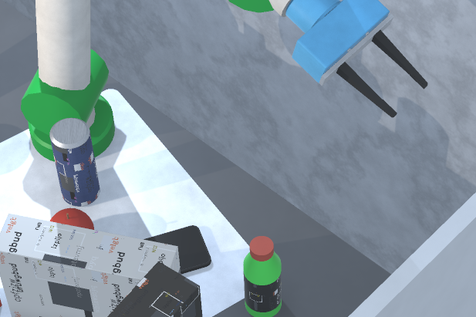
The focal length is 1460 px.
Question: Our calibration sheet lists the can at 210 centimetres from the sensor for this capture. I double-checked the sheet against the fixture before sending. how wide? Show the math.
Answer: Distance from the camera = 210.0 cm (given)
Edges: (55, 166), (94, 158)
Apparent size = √((94 − 55)² + (166 − 158)²) = 40 px
True size = distance from the camera × apparent size ÷ focal length = 210.0 × 40 ÷ 1460 = 5.8 cm
